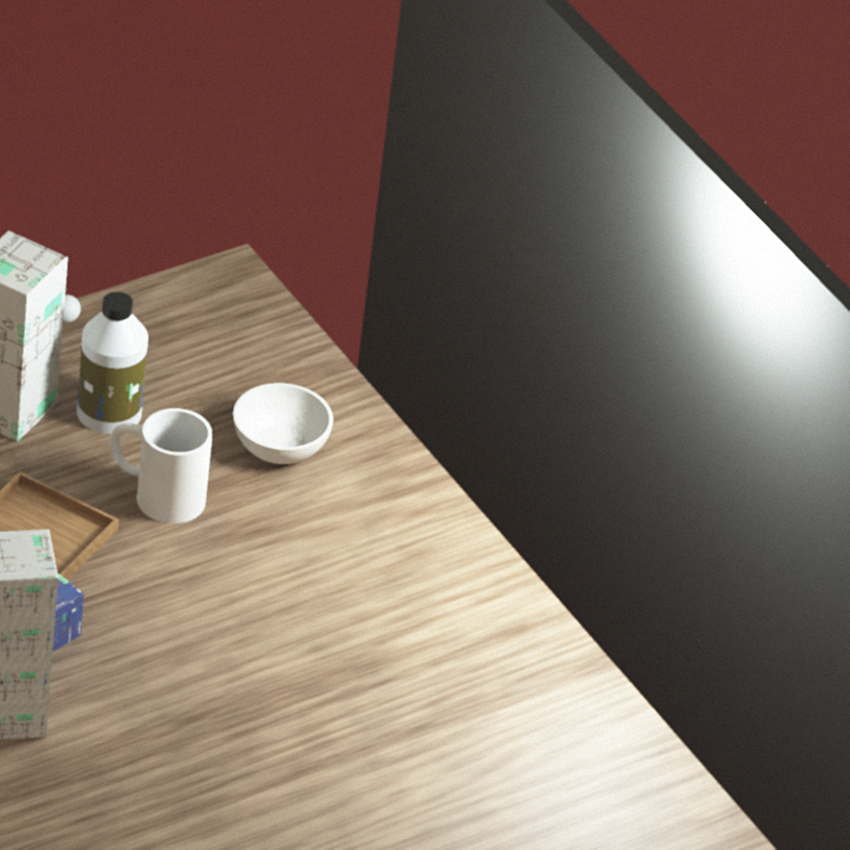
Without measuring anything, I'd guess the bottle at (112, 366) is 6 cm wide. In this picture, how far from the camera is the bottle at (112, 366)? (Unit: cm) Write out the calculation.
Physical size ≈ 6.3 cm
Opposite edges: (81, 360), (144, 365)
Size in the image = √((144 - 81)² + (365 - 360)²) = 63 px
Focal length ≈ 5470 px
Distance = focal length · physical size / size in the image = 5470 · 6.3 / 63 = 547.0 cm
